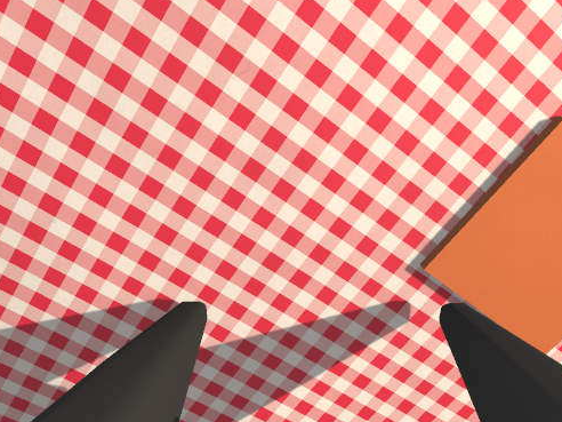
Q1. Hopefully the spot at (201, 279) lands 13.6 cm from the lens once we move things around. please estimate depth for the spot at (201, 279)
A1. 10.5 cm

